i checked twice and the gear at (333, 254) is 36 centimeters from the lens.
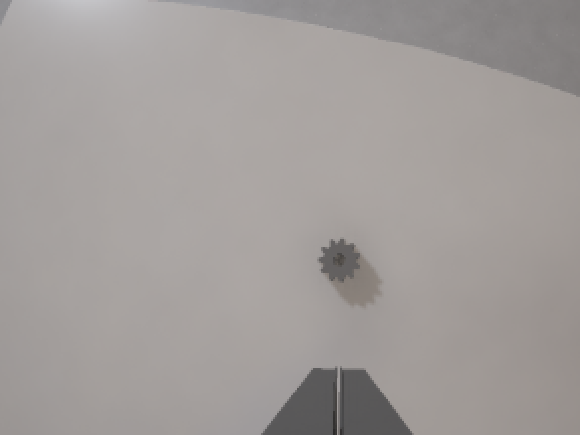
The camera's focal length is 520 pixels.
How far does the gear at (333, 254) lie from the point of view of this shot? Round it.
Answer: 36 centimeters
